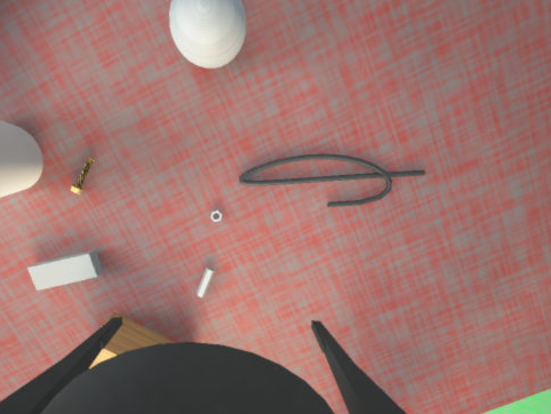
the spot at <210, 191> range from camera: 26.7 cm
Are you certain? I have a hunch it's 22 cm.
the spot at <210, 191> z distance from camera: 26.7 cm
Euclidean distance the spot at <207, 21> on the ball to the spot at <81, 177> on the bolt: 16.9 cm
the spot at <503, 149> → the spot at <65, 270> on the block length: 42.6 cm
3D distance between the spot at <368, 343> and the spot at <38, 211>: 36.2 cm
